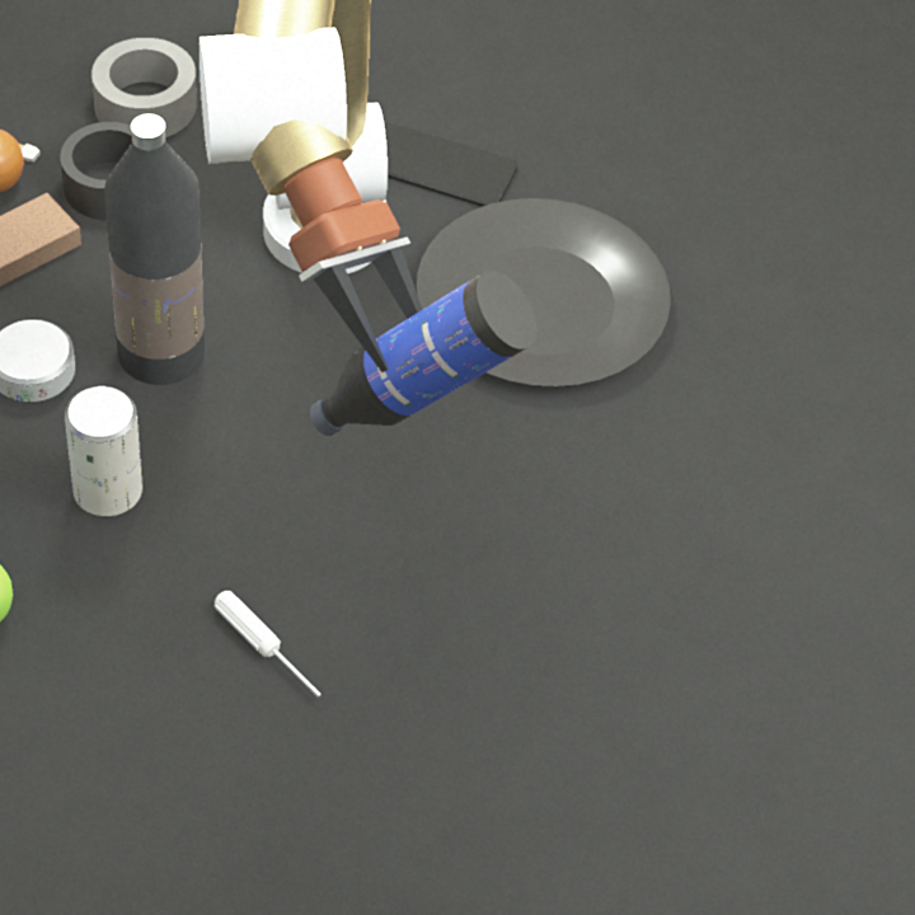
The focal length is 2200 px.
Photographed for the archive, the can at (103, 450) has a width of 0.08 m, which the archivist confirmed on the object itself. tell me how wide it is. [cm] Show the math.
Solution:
Actual size ≈ 8.0 cm (as stated)
There's nothing to calculate: the width is 8.0 cm.
